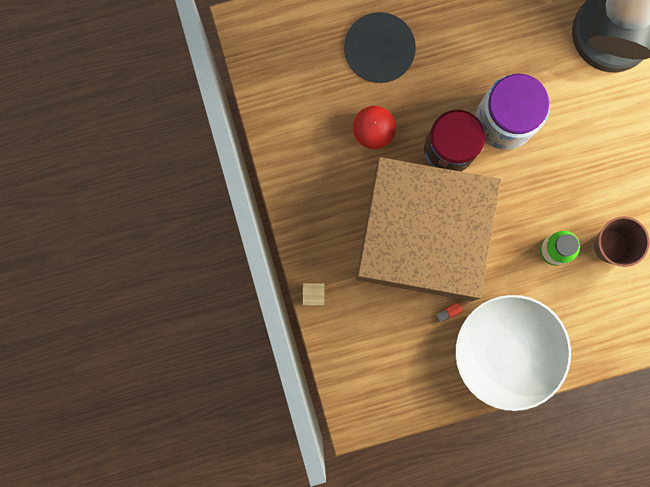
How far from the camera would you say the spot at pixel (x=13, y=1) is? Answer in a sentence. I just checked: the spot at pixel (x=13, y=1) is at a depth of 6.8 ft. I'll go with the given 6.8 ft.
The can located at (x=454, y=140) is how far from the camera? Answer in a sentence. The camera is 4.7 ft from the can located at (x=454, y=140).
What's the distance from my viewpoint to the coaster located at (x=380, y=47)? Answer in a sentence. The depth is 5.1 ft.
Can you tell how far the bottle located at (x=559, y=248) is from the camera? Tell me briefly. 4.8 ft.
